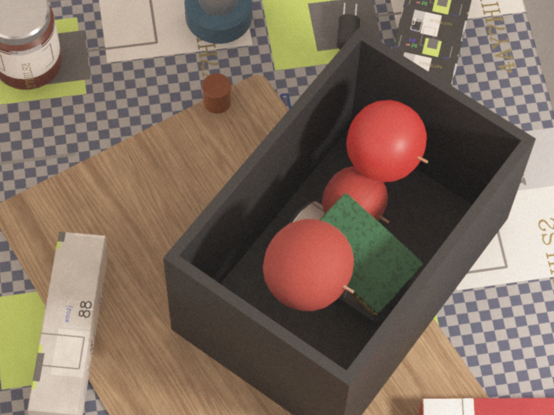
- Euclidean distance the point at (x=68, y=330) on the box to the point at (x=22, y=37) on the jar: 0.3 m
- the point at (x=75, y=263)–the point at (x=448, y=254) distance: 0.37 m
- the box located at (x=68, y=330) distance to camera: 1.46 m
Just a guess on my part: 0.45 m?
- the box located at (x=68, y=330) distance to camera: 1.46 m
